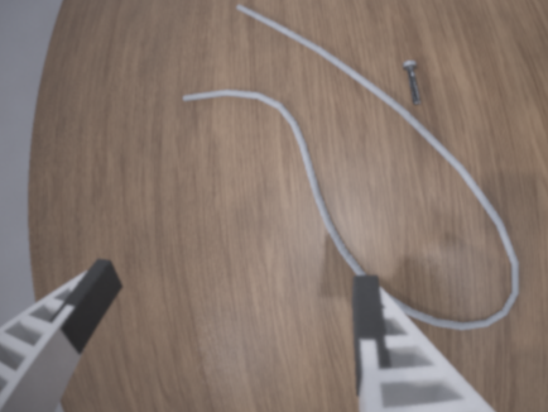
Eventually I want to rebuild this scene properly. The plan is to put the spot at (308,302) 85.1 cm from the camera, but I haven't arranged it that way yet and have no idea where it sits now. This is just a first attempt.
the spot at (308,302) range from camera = 24.8 cm.
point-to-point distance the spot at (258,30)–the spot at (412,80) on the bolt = 15.6 cm.
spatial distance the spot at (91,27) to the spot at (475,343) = 62.7 cm.
